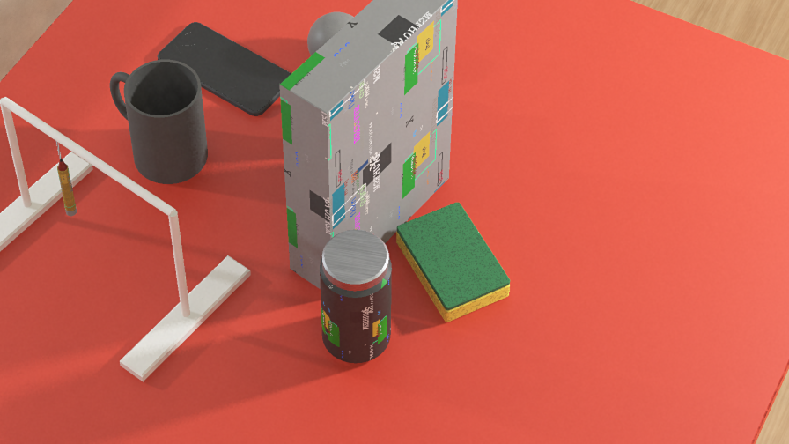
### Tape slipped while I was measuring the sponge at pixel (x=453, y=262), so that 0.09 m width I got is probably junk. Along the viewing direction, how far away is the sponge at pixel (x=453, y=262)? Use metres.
1.9 m.

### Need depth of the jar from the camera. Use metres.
1.76 m.

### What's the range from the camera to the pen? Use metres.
1.85 m.

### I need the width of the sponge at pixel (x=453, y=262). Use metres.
0.08 m.

